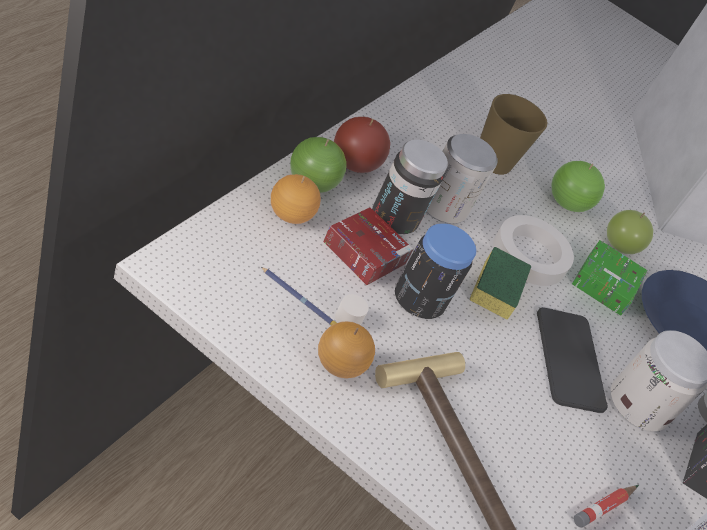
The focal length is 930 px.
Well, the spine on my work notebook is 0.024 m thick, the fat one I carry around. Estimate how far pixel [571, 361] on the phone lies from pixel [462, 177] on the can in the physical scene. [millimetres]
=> 280 millimetres
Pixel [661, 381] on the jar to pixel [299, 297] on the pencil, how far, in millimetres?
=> 443 millimetres
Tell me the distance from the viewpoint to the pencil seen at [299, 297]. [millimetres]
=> 1126 millimetres
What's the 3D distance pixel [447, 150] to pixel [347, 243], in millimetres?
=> 199 millimetres
